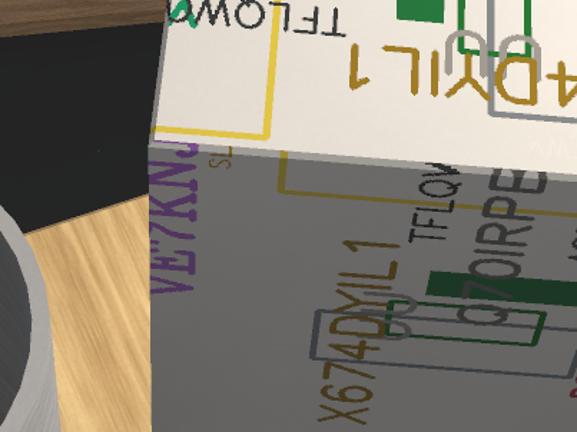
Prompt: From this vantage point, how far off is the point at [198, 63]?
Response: 283 millimeters

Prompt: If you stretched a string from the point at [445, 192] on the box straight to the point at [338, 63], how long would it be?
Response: 26 millimeters

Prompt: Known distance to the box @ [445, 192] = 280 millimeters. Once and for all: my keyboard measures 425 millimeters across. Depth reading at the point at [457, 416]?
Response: 338 millimeters

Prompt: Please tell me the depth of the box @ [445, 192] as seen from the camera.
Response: 280 millimeters

